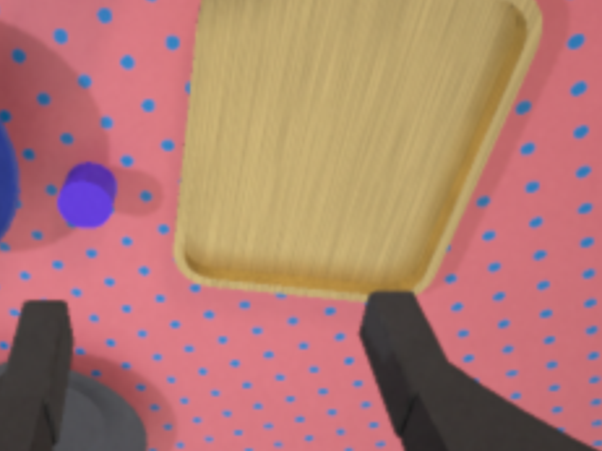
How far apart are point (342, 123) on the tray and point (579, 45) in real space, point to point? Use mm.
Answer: 125 mm
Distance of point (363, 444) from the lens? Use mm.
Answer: 537 mm
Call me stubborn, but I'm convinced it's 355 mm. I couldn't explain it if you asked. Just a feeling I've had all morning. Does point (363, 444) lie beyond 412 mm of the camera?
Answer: yes
